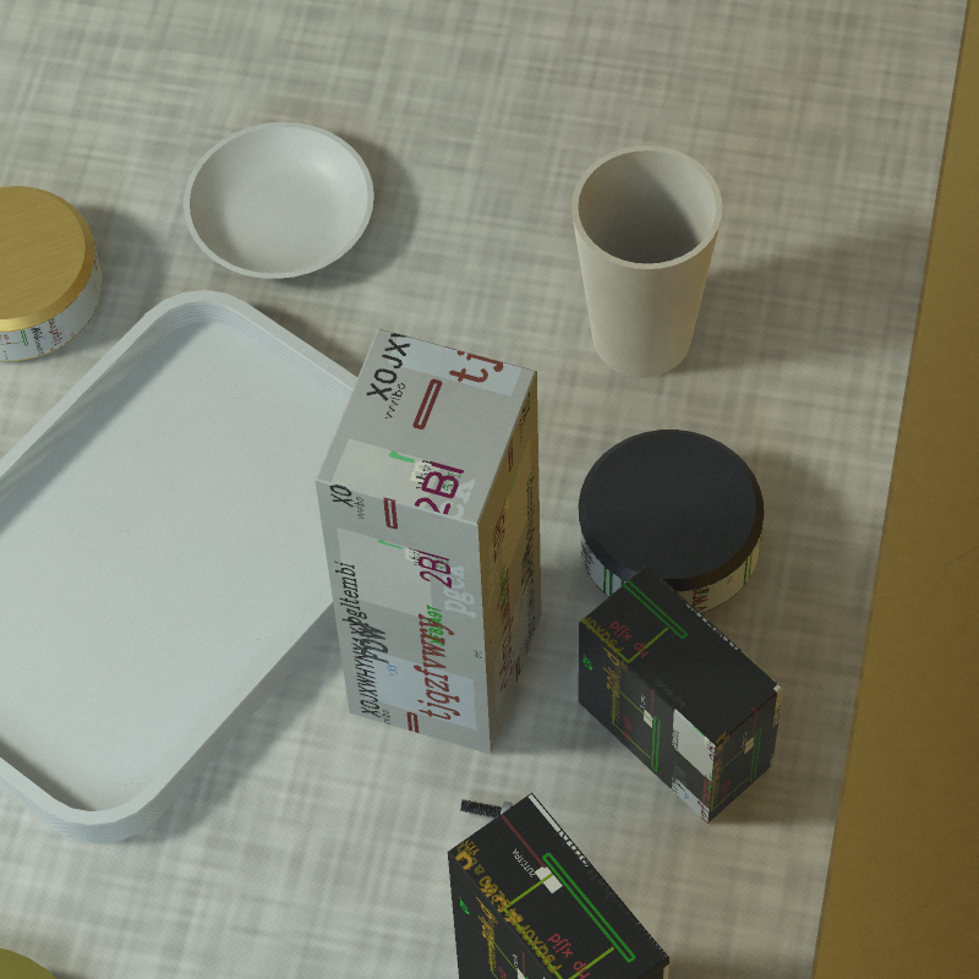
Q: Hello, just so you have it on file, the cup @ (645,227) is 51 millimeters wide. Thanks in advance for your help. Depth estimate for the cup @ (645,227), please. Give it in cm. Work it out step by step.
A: Physical span = 5.1 cm, as given
Endpoints: (582, 270), (712, 250)
Apparent span = sqrt((712 - 582)^2 + (270 - 250)^2) = 132 px
Focal length: about 3000 px
Depth = focal length * physical span / apparent span = 3000 * 5.1 / 132 = 115.9 cm
